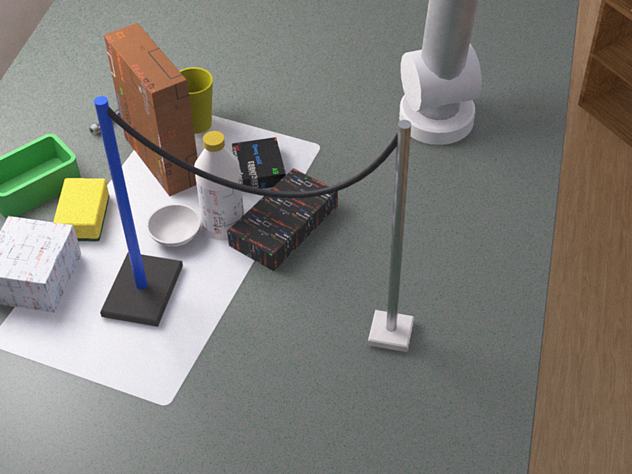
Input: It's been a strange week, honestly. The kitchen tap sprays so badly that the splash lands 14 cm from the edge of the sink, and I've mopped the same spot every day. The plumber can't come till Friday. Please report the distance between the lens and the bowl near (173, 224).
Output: 162 cm
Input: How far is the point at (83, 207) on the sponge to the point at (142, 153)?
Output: 15 cm
